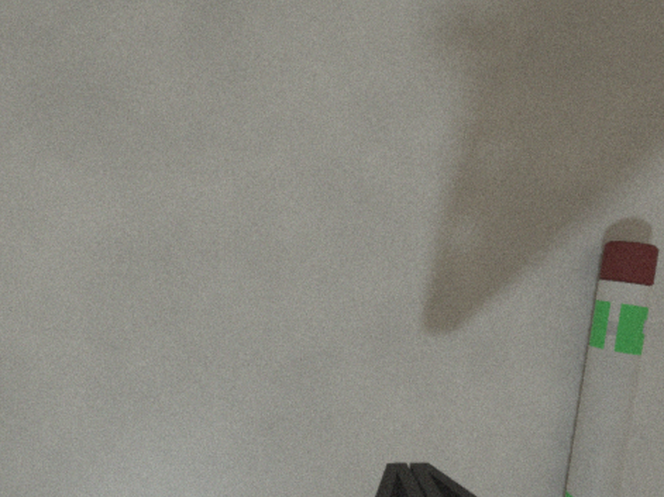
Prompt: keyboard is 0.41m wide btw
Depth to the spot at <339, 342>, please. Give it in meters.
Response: The camera is separated from the spot at <339, 342> by 0.162m.

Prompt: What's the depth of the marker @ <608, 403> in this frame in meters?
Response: The distance from the camera to the marker @ <608, 403> is 0.151m.

